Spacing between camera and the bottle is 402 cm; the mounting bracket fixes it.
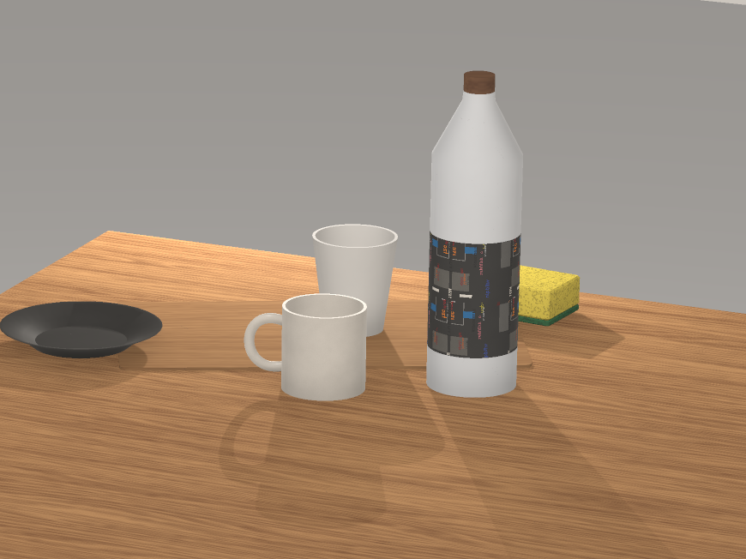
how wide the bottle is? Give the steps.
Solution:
Distance: about 402.0 cm (your figure)
Edge pixels: (429, 232), (519, 235)
Span in the image = sqrt((519 - 429)^2 + (235 - 232)^2) = 90 px
Focal length: about 4180 px
True span = distance * span in the image / focal length = 402.0 * 90 / 4180 = 8.7 cm
